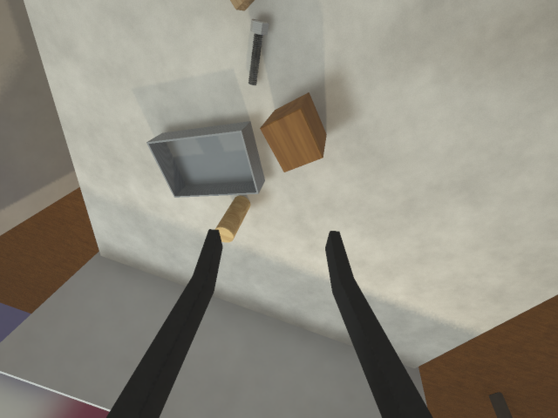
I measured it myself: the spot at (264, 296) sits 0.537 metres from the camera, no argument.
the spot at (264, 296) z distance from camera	0.537 metres
